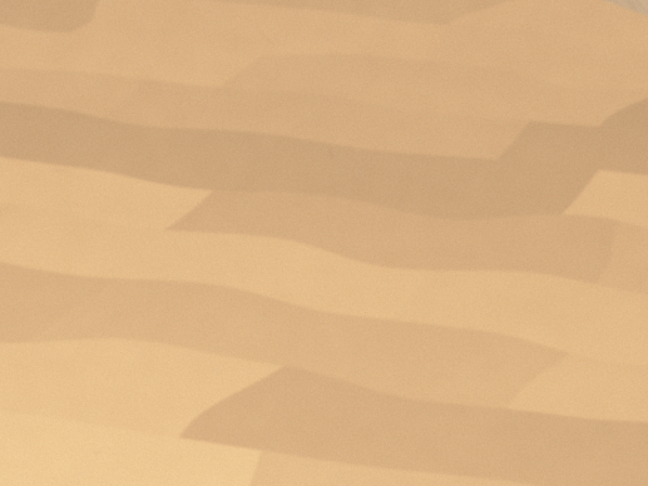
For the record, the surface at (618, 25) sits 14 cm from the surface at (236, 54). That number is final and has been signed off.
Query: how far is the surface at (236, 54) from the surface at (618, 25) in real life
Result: Straight line: 14 cm.
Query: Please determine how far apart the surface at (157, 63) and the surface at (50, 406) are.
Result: 29.2 cm
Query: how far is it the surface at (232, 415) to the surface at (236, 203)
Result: It comes to 15.7 cm.
